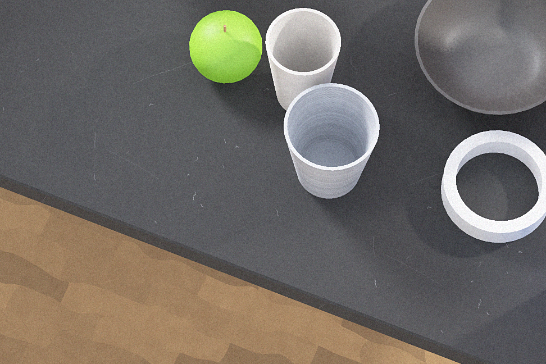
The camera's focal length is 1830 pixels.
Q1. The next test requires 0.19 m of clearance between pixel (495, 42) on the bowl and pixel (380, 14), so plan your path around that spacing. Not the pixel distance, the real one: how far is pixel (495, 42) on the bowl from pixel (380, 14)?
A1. Straight line: 0.11 m.

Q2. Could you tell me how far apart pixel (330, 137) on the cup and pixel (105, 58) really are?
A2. I get 0.22 m.

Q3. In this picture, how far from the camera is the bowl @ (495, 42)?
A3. I'd say 1.68 m.

